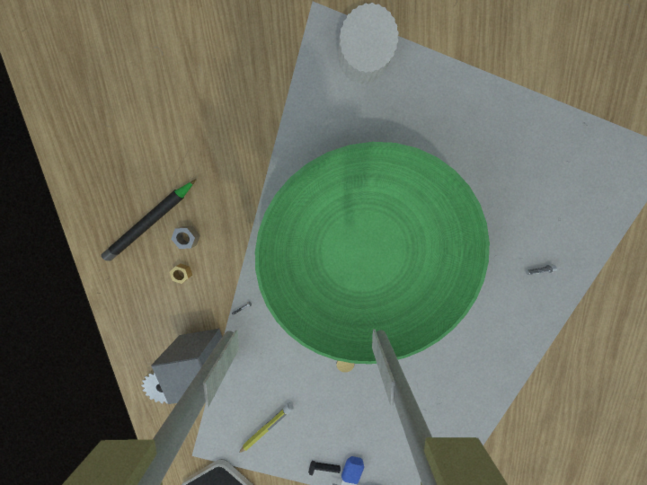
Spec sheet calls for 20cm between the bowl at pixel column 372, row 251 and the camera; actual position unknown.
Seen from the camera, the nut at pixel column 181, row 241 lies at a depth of 22.6cm.
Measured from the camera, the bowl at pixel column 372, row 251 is 22.8cm away.
